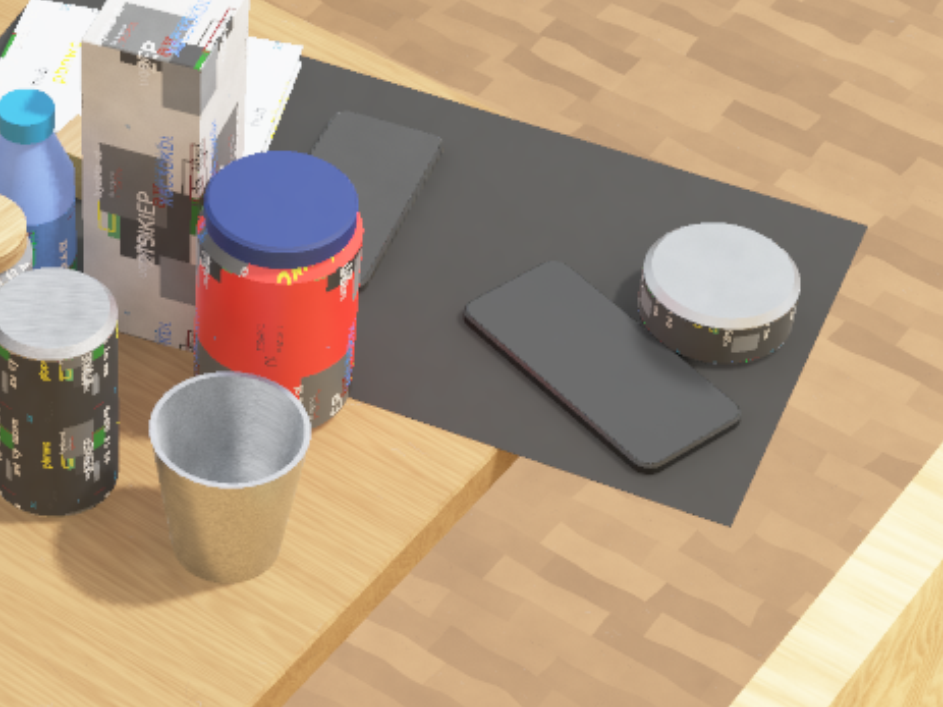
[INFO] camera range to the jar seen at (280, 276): 143 centimeters
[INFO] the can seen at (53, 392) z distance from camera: 140 centimeters
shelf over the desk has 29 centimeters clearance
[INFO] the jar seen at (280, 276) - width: 8 centimeters
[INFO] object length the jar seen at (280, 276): 12 centimeters
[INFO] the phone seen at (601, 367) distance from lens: 154 centimeters
